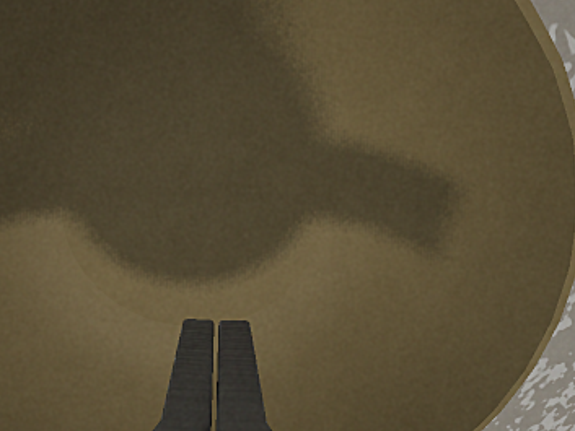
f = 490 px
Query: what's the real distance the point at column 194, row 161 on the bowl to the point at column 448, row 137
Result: 6.9cm.
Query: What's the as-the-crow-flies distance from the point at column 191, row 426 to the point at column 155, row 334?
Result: 8.8cm.
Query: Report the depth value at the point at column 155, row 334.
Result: 15.6cm.
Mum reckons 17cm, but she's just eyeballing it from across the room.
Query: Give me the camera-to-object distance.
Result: 15.6cm.
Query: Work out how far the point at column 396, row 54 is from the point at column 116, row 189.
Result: 8.5cm.
